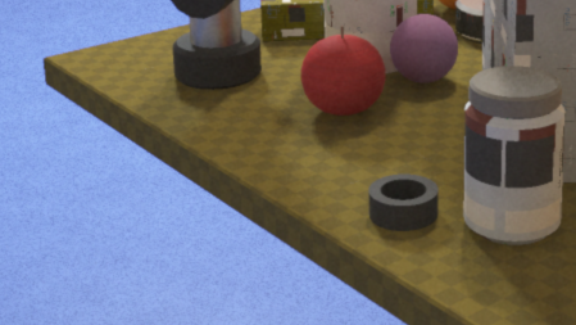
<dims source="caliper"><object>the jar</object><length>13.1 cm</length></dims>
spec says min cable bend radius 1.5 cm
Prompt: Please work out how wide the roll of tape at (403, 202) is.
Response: 5.2 cm.

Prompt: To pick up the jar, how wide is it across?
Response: 7.1 cm.

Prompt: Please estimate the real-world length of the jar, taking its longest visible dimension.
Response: 13.1 cm.

